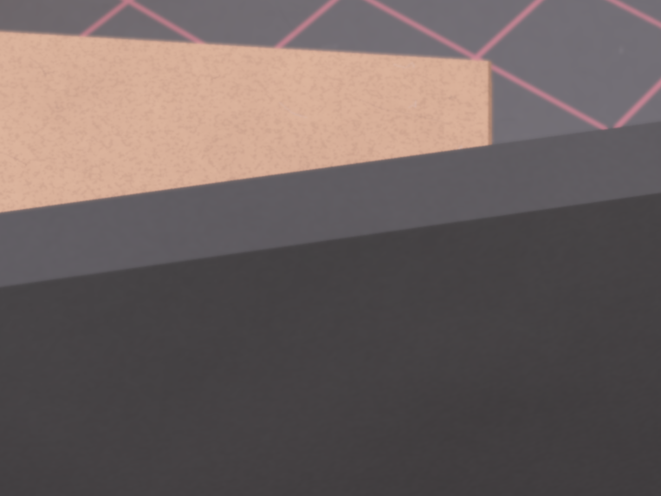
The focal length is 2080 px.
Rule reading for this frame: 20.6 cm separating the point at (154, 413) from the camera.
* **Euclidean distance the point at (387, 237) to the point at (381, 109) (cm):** 19.6
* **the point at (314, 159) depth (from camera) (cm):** 37.9
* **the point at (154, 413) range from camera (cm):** 20.6
